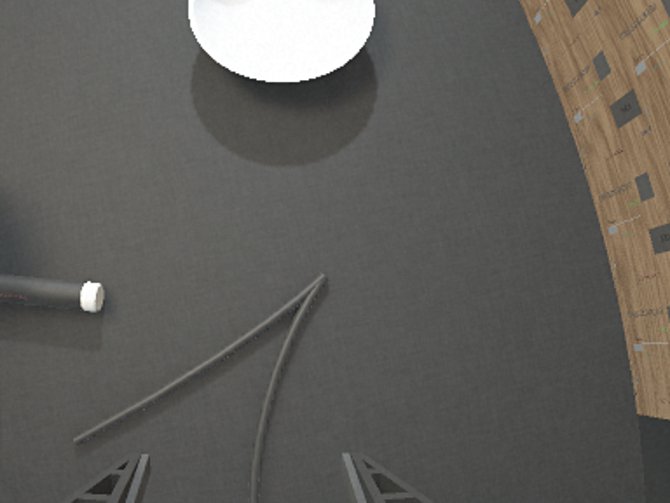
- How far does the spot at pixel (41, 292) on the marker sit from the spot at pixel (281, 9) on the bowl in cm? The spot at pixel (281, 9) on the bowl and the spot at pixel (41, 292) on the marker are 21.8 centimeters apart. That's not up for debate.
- 21.8 centimeters.
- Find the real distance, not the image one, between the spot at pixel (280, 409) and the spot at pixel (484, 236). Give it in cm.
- ~14.9 centimeters.
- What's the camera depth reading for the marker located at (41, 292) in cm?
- ~26.6 centimeters.
